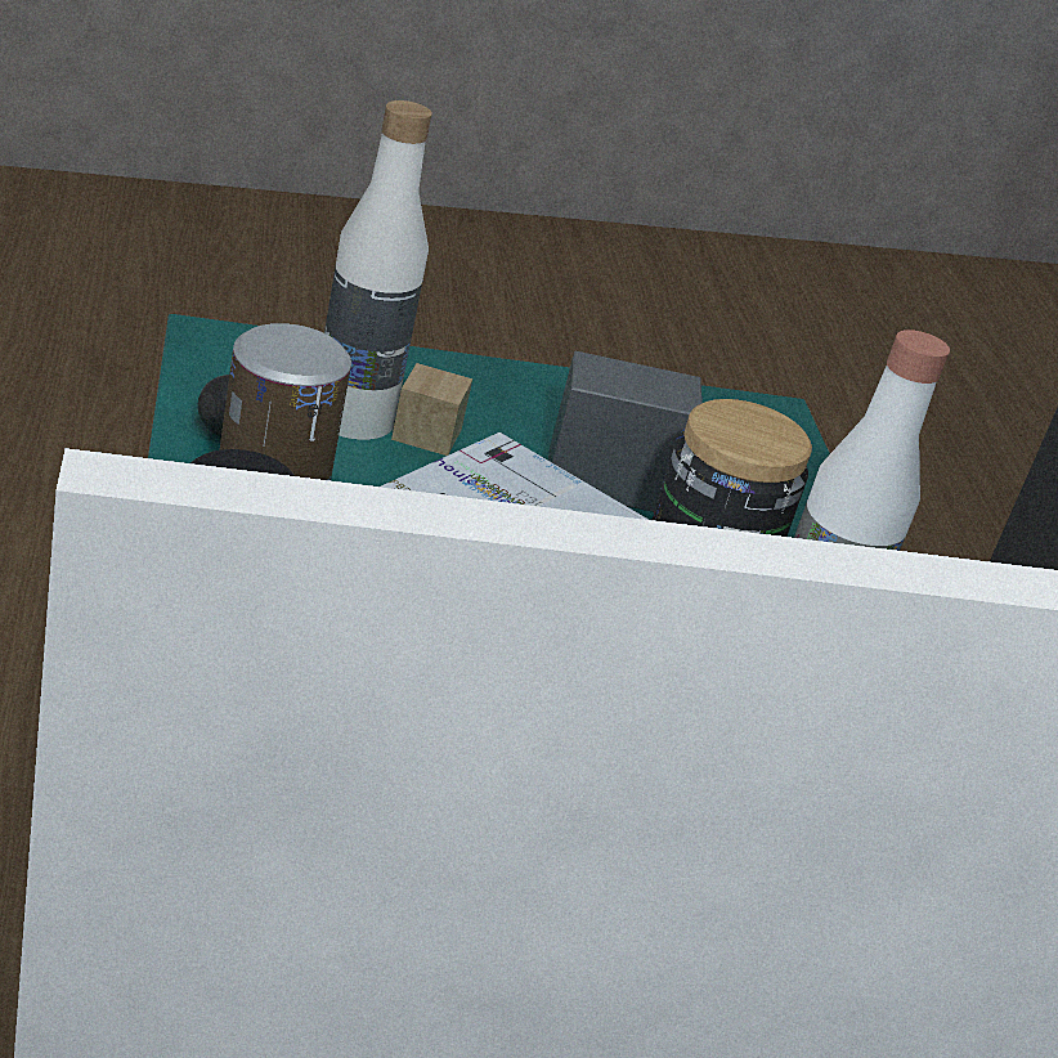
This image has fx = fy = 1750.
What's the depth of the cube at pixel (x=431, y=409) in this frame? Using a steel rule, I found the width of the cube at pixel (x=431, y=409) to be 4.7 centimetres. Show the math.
Real size ≈ 4.7 cm, as given
Edges: (399, 400), (463, 418)
Size in pixels = √((463 - 399)² + (418 - 400)²) = 66 px
Depth = focal length · real size / size in pixels = 1750 · 4.7 / 66 = 124.6 cm
